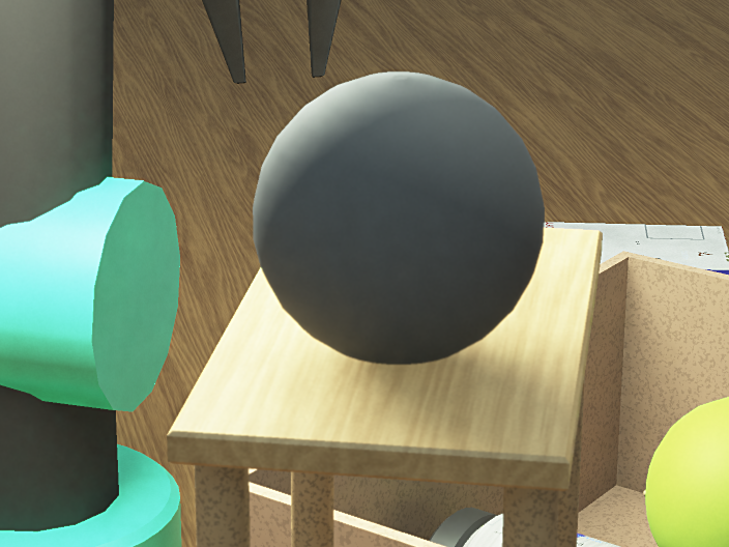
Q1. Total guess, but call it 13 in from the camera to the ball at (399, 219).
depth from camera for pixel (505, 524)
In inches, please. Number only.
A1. 18.8

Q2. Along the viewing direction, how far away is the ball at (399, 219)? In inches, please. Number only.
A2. 18.3

